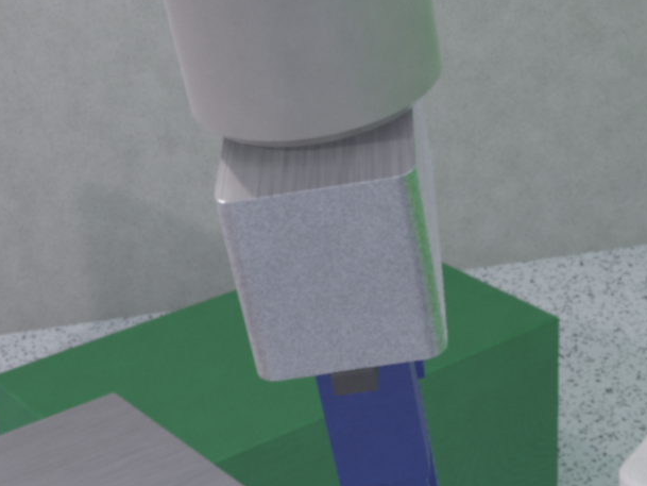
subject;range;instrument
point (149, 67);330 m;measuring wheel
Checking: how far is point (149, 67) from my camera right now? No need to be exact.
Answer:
That 330 m doesn't fit this picture. I'd estimate 330 centimetres.
